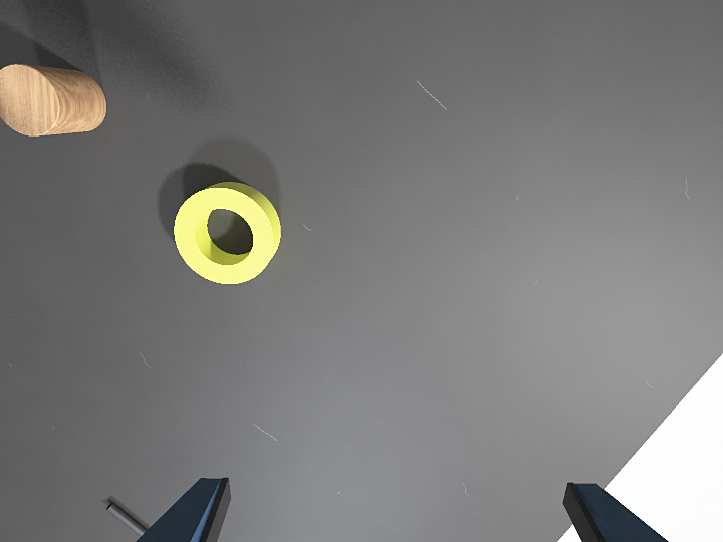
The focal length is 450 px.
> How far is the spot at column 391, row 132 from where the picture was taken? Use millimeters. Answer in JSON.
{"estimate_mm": 241}
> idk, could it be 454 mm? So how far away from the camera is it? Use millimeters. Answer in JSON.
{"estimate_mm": 241}
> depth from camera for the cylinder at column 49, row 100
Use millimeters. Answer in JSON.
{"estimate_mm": 204}
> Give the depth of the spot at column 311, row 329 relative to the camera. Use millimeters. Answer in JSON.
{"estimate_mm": 283}
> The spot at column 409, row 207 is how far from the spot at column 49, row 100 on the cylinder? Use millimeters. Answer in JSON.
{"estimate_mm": 180}
